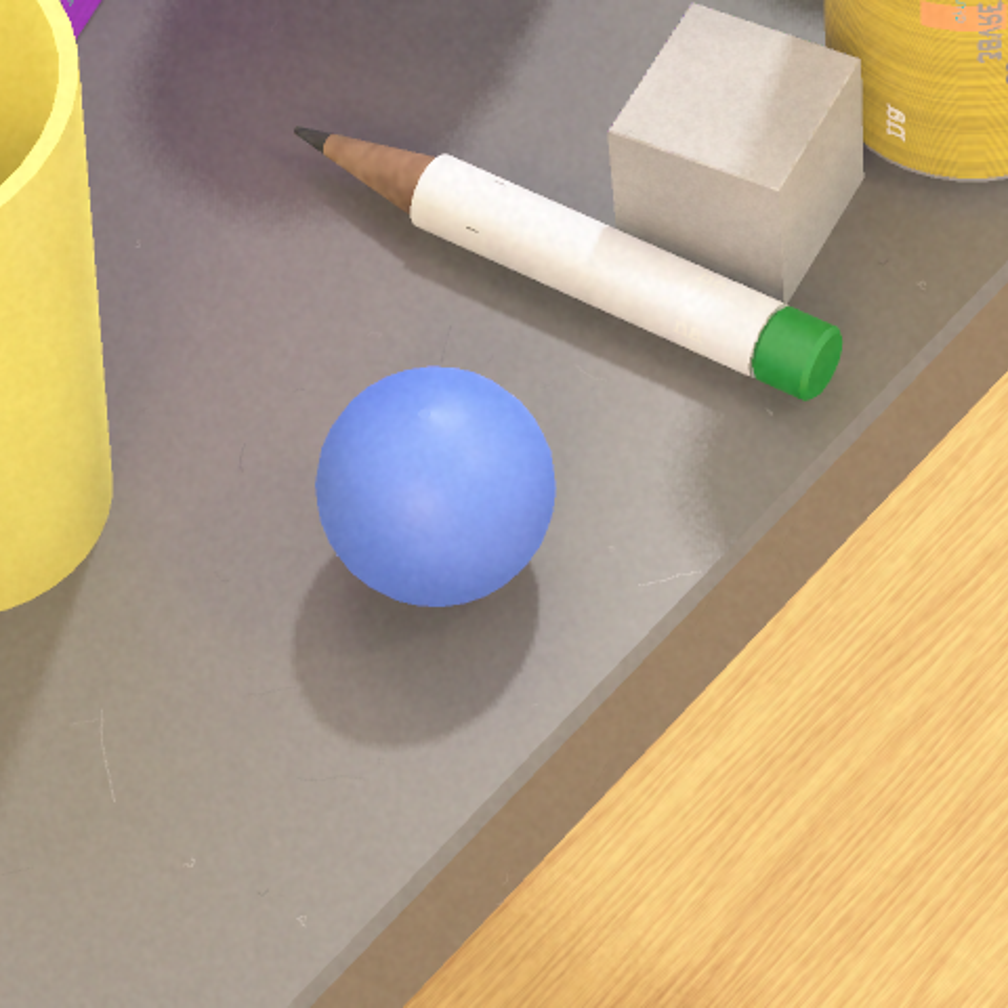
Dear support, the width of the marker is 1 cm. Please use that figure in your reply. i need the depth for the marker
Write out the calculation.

True size = 1.0 cm (from the question)
Edge pixels: (549, 284), (580, 215)
Size in pixels = √((580 - 549)² + (284 - 215)²) = 76 px
Focal length ≈ 4510 px
Depth = focal length × true size / size in pixels = 4510 × 1.0 / 76 = 59.3 cm
